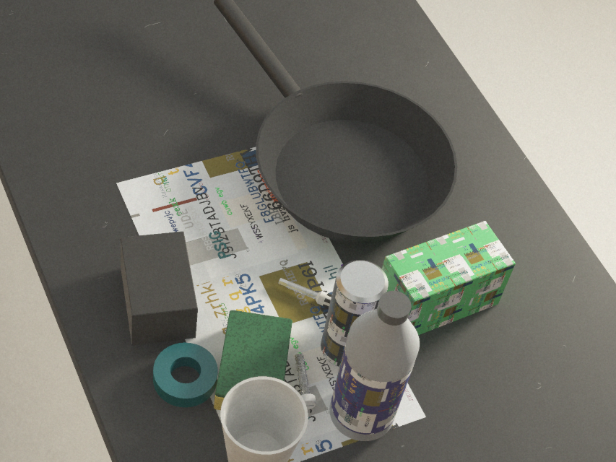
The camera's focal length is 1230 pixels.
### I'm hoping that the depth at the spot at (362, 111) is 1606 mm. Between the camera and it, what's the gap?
about 1531 mm

